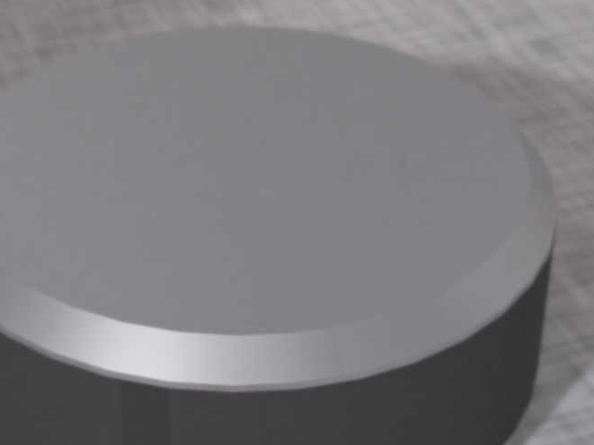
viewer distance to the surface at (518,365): 20.9 cm.
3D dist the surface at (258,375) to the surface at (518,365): 4.1 cm.
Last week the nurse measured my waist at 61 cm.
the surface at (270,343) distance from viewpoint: 18.6 cm.
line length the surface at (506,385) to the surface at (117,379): 5.2 cm.
